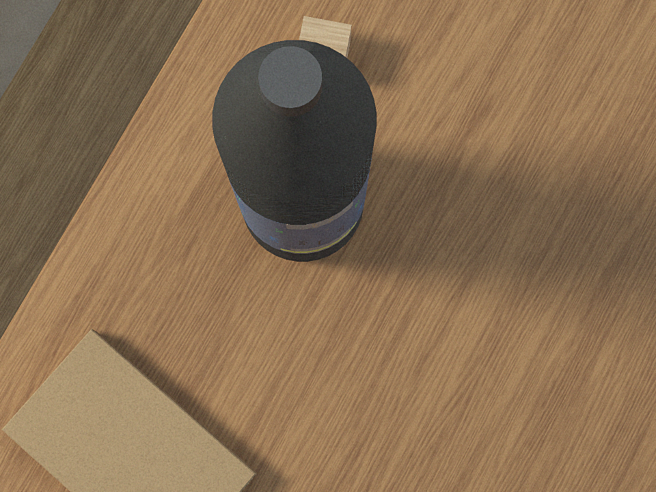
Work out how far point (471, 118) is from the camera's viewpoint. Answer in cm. roughly 90.4 centimetres
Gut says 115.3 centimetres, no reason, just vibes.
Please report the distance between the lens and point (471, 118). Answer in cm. roughly 90.4 centimetres
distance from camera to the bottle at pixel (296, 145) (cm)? roughly 62.4 centimetres
